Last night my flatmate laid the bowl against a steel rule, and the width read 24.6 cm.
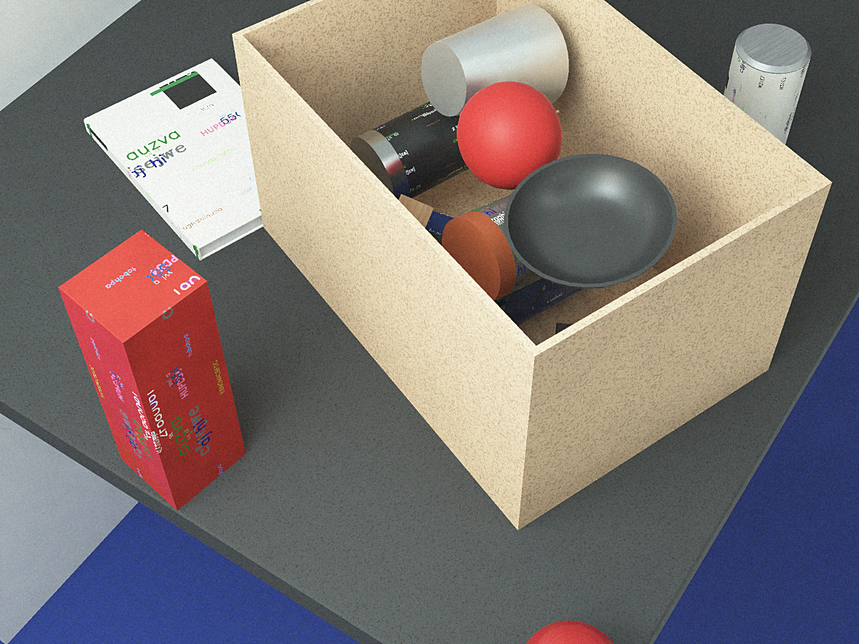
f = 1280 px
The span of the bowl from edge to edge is 24.6 cm.
